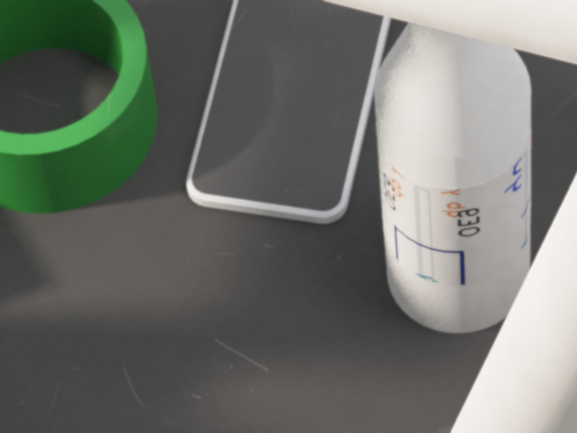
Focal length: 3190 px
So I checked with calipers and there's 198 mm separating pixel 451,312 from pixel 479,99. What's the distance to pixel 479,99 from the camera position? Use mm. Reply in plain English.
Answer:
That's 1637 mm.
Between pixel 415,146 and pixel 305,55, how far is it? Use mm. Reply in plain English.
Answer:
I get 263 mm.
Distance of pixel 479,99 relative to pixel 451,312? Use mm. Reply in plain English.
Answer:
Straight line: 198 mm.
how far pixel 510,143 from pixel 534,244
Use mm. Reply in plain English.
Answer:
It comes to 185 mm.
